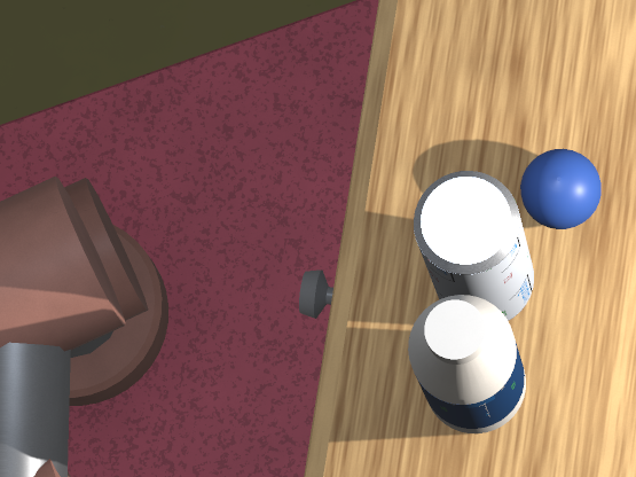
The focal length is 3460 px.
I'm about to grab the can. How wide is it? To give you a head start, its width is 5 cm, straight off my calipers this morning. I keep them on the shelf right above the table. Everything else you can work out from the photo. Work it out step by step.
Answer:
Physical size = 5.0 cm (given)
So the width is 5.0 cm.
